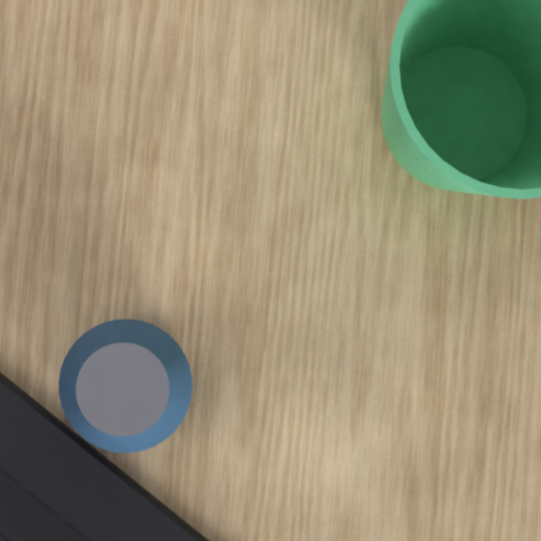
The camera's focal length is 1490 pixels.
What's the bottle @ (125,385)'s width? 45 mm
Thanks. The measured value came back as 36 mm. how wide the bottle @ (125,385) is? 36 mm
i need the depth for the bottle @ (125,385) 381 mm
